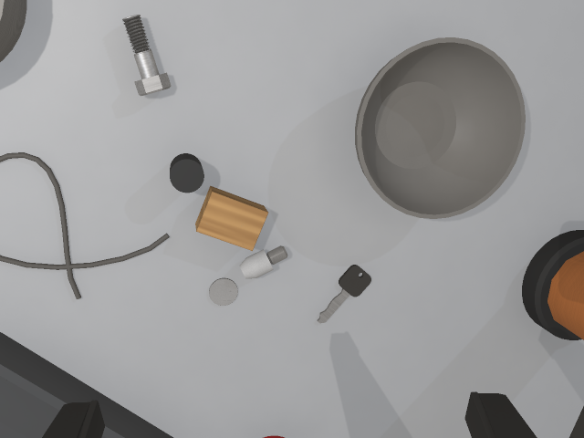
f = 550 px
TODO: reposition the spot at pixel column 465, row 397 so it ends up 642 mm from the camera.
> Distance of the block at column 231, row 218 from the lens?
373 mm
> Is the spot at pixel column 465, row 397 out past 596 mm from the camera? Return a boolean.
False
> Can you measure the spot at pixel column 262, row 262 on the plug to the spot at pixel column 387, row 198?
98 mm
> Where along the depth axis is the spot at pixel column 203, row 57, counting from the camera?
365 mm
